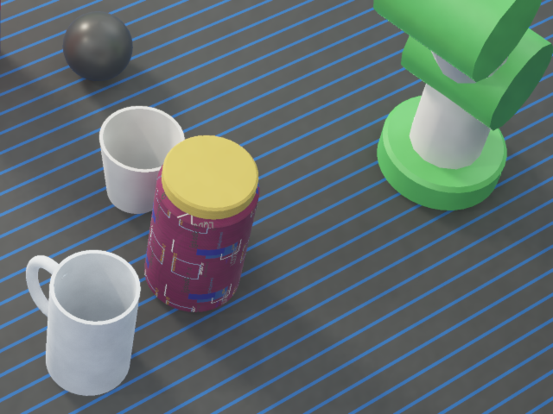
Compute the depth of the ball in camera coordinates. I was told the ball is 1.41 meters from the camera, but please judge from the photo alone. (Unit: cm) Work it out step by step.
Real size: about 6.5 cm
Edges: (63, 46), (132, 46)
Apparent size = 132 - 63 = 69 px
Focal length: about 1540 px
Distance = focal length * real size / apparent size = 1540 * 6.5 / 69 = 145.1 cm
